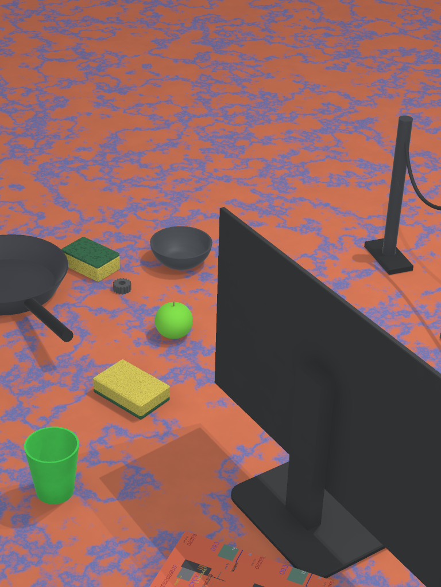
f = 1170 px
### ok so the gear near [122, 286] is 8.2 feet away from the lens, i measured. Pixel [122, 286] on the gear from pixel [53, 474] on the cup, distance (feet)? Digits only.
2.2

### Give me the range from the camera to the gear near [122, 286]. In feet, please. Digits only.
8.2

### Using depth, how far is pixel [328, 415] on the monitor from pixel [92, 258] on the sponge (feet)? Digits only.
3

